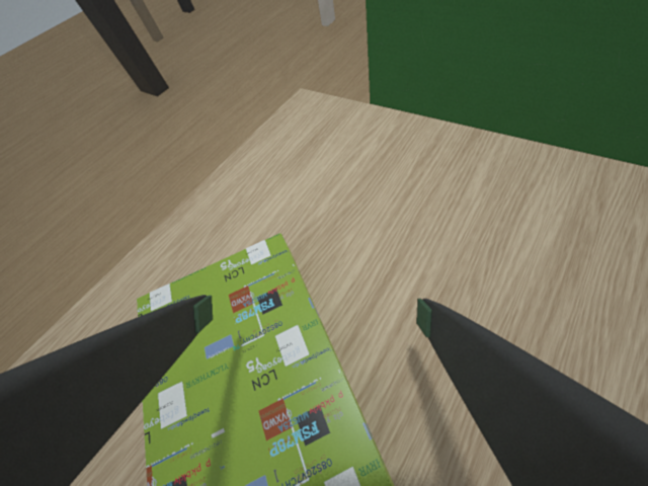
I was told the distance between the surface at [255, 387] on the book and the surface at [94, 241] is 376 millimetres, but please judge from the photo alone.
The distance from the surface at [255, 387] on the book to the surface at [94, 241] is 1485 millimetres.
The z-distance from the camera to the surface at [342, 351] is 207 millimetres.
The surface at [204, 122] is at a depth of 1653 millimetres.
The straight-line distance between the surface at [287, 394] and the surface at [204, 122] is 1795 millimetres.
